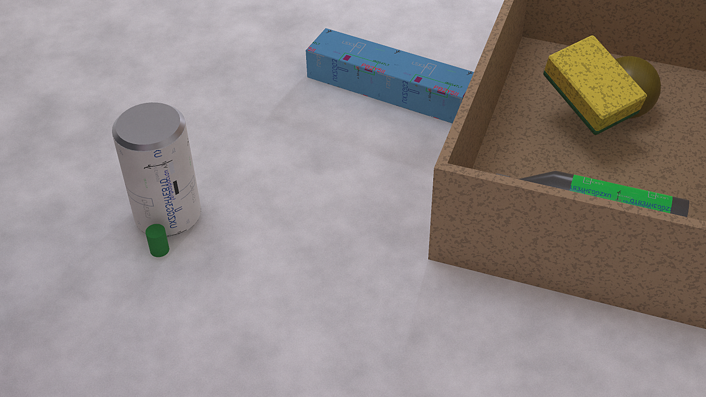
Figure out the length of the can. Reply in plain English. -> The longest visible dimension of the can is 13.2 cm.
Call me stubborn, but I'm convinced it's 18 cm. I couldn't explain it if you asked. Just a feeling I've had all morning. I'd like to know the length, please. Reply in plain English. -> Along its longest axis, the can measures 13.2 cm.
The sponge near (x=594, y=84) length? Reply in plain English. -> The overall length of the sponge near (x=594, y=84) works out to 9.6 cm.
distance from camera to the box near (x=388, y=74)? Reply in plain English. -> The box near (x=388, y=74) sits 104.7 cm from the camera.
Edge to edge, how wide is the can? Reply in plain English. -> The width of the can is 6.4 cm.
